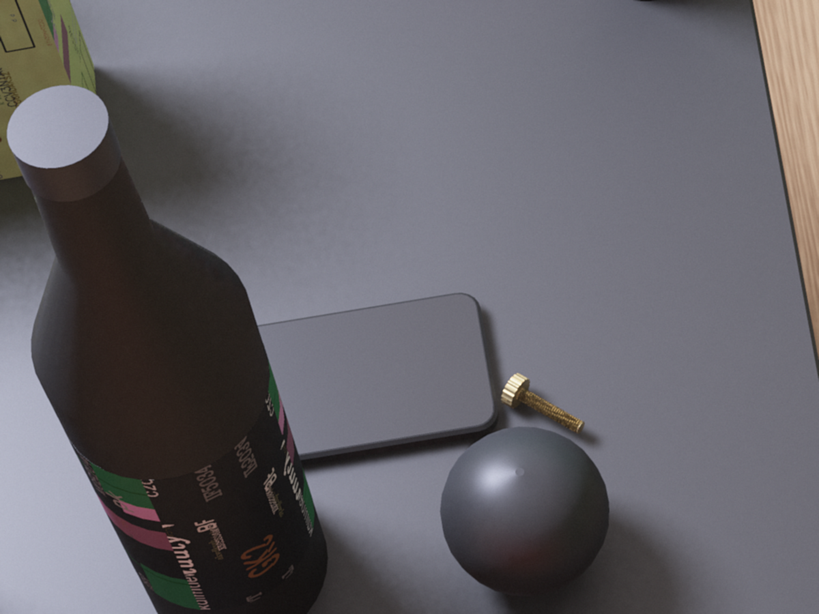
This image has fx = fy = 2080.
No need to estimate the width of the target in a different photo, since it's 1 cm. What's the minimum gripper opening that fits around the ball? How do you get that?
Depth ≈ 81.0 cm
Endpoints: (440, 511), (609, 511)
Size in pixels = 609 - 440 = 169 px
Real size = depth × size in pixels / focal length = 81.0 × 169 / 2080 = 6.6 cm
